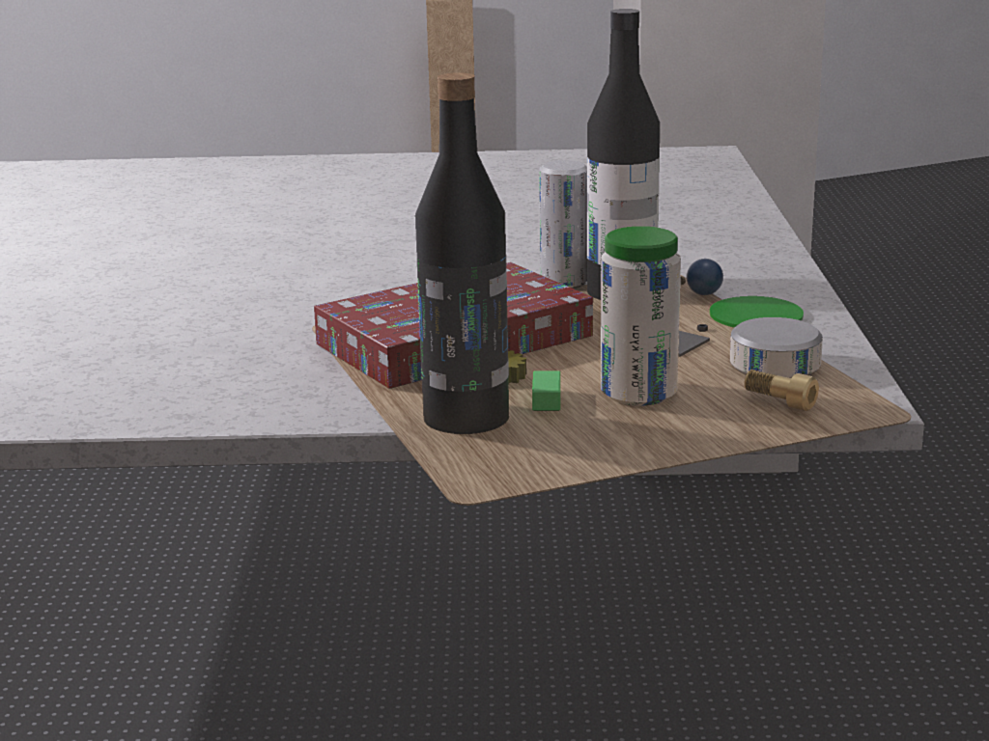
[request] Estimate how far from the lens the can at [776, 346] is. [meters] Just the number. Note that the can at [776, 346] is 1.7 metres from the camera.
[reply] 1.7
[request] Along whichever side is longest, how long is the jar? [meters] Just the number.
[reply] 0.19
